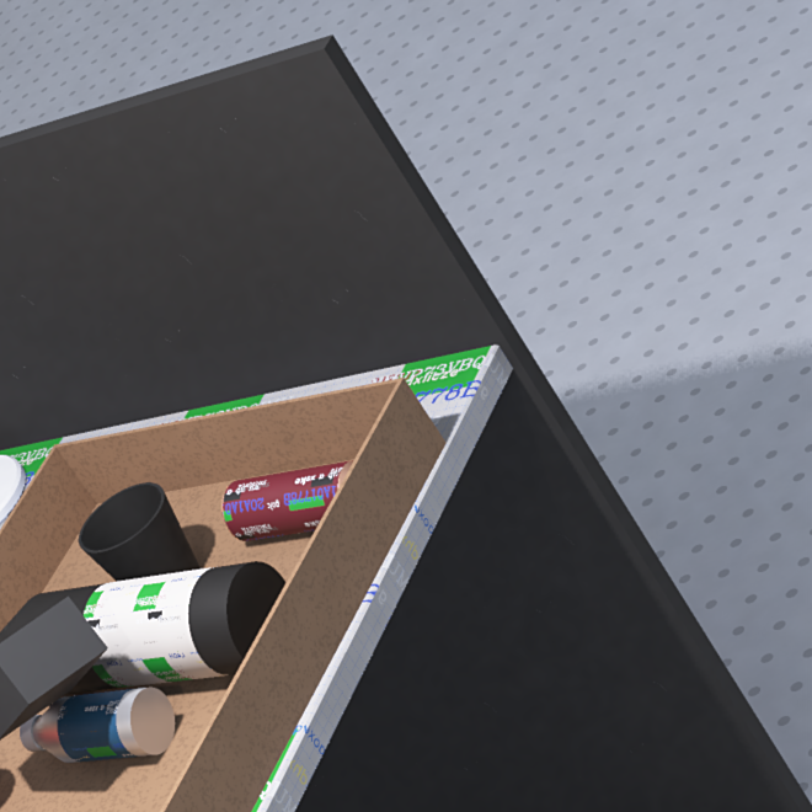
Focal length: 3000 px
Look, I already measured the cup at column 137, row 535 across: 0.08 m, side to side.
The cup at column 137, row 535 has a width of 0.08 m.
